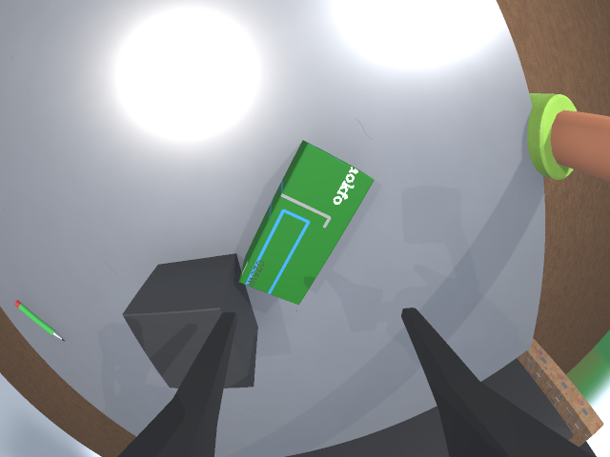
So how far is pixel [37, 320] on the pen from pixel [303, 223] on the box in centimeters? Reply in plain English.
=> The vector from pixel [37, 320] on the pen to pixel [303, 223] on the box has a length of 37.8 centimeters.
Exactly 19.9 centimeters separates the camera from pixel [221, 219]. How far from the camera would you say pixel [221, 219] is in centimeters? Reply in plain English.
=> Measured from the camera, pixel [221, 219] is 19.9 centimeters away.
